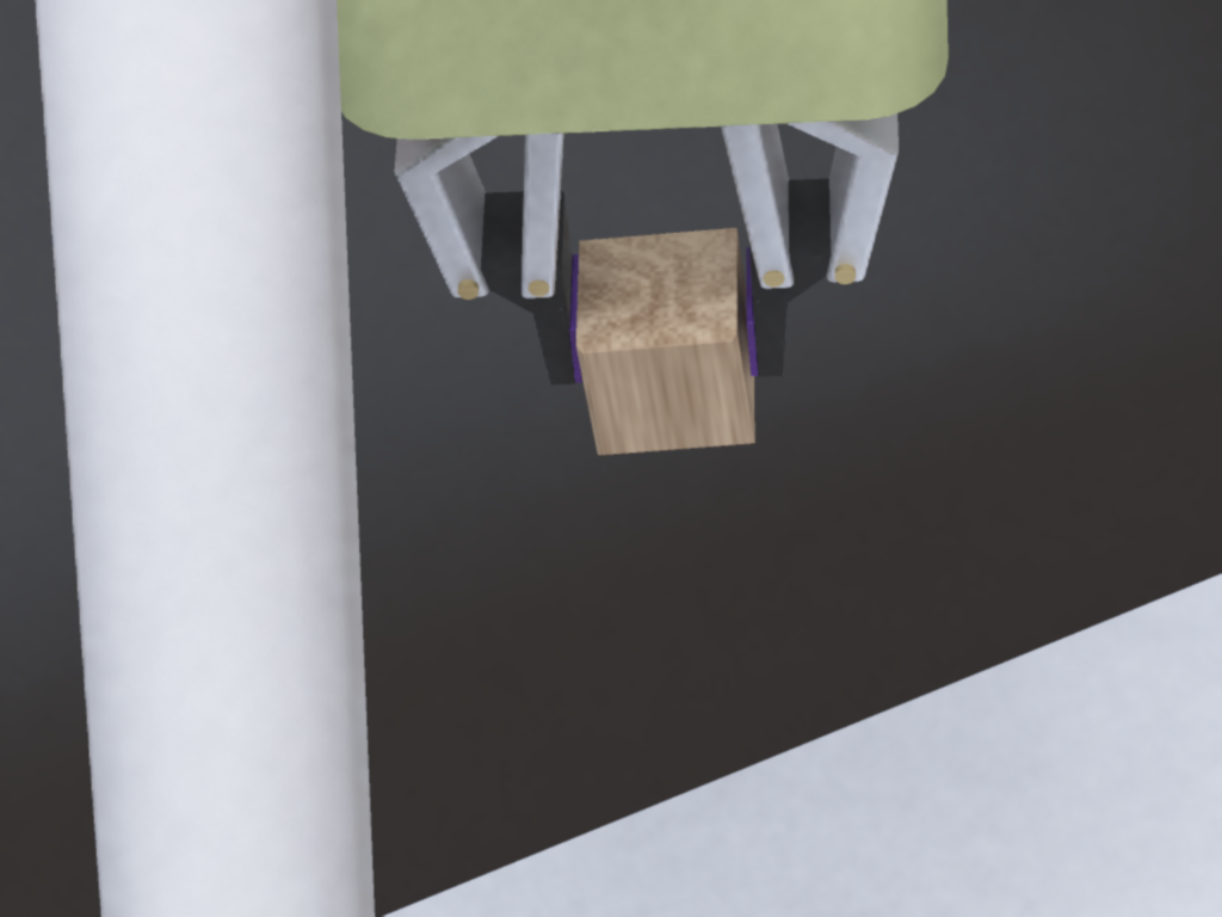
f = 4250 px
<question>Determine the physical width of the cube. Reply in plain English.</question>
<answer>Around 0.04 metres across.</answer>
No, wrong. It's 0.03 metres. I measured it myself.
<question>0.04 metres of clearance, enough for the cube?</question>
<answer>yes</answer>
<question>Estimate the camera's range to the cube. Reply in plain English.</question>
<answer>0.74 metres from the camera.</answer>
